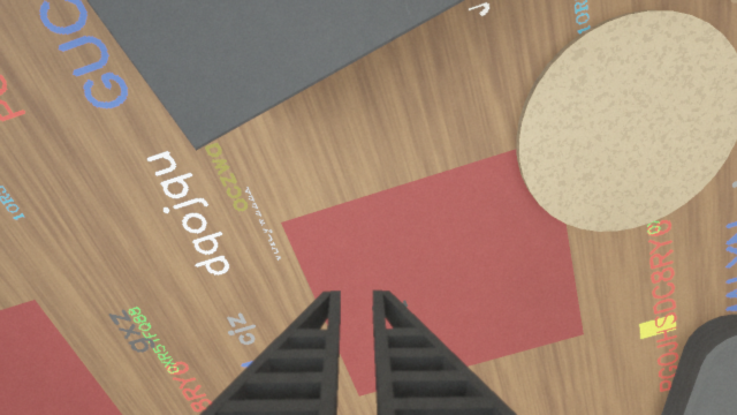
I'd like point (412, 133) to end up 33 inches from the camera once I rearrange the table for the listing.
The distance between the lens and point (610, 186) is 8.9 inches.
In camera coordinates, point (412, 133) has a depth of 8.5 inches.
